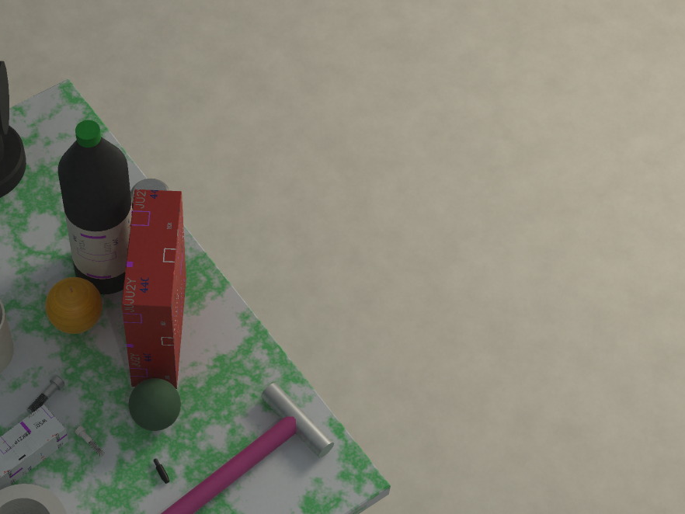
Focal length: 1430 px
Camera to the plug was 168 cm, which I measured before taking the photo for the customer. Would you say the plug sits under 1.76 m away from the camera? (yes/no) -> Yes.
